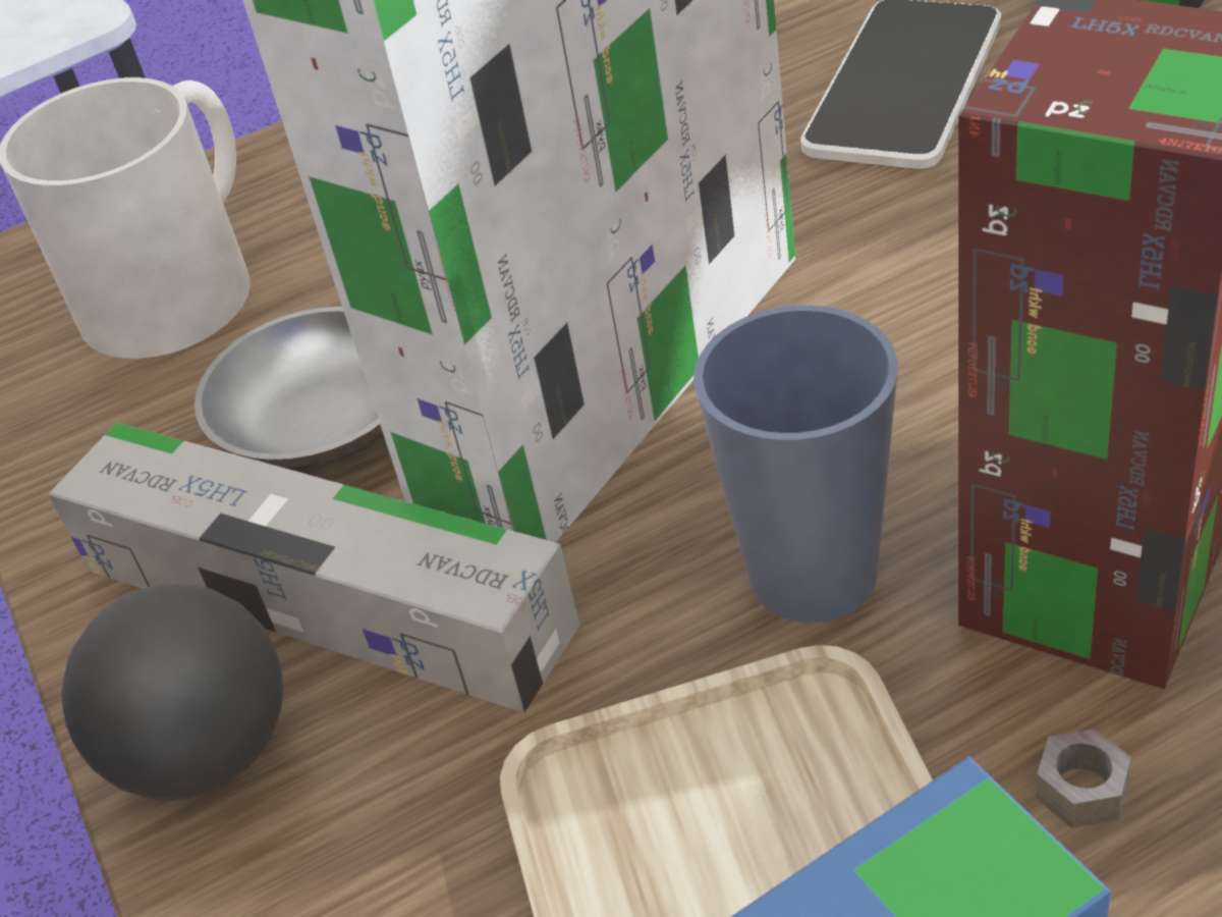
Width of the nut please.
0.026 metres
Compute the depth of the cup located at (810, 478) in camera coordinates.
0.533 metres
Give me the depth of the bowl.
0.724 metres
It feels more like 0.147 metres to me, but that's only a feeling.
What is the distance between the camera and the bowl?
0.724 metres
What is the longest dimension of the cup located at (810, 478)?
0.111 metres
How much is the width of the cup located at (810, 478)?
0.058 metres
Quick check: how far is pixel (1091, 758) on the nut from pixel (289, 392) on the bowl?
0.372 metres
